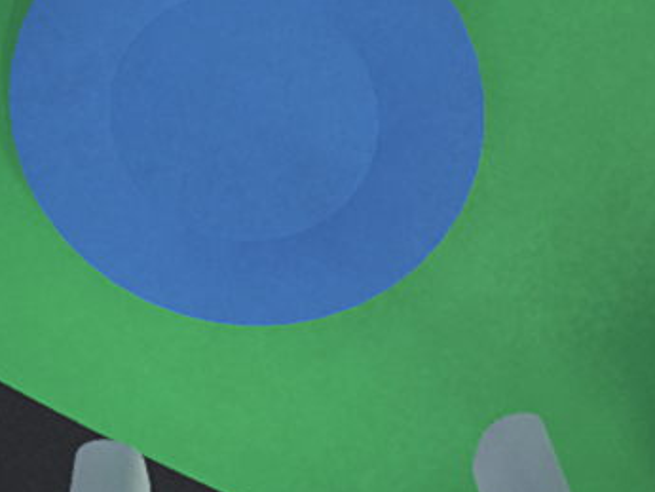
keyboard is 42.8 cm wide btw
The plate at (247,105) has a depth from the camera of 32.7 cm.
